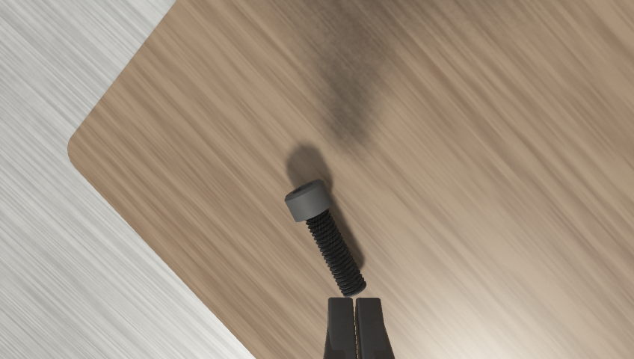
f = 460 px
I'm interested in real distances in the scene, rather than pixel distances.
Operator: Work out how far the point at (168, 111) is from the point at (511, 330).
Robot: 6 in
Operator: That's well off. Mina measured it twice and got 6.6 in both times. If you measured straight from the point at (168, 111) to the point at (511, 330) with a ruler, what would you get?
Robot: 6.6 in
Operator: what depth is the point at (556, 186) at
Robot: 6.5 in
